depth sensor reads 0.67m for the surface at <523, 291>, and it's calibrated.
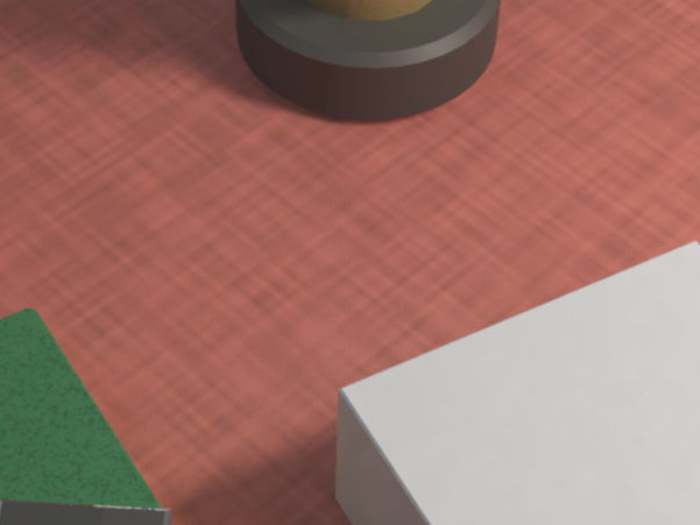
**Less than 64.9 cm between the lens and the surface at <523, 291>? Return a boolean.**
false

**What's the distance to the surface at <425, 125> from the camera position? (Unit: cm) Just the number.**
72.7

